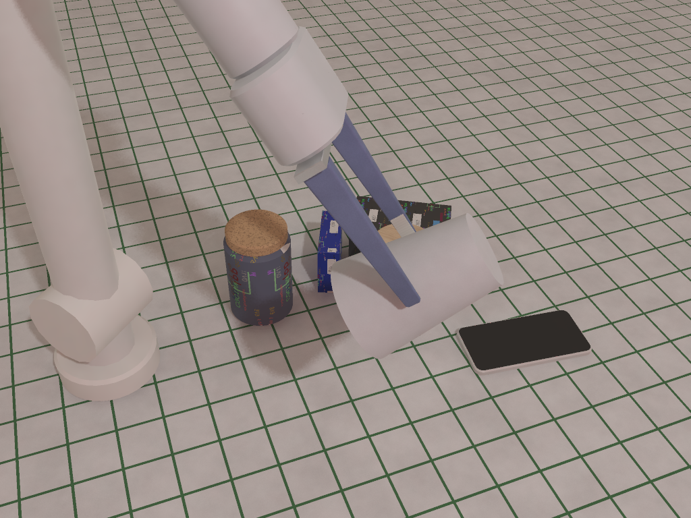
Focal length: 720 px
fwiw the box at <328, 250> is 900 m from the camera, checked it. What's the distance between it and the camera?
That 900 m doesn't fit this picture. I'd estimate 896 millimeters.
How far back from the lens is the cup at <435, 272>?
roughly 500 millimeters
